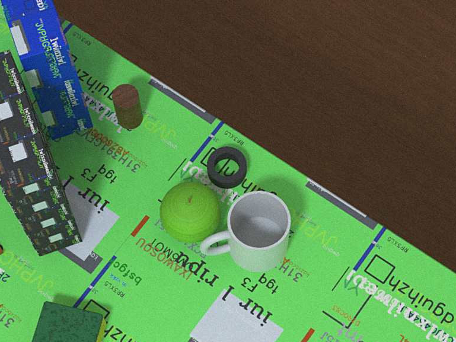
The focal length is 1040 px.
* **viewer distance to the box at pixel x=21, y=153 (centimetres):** 110.1
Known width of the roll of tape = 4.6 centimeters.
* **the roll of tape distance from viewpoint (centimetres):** 123.8
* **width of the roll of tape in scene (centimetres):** 4.6
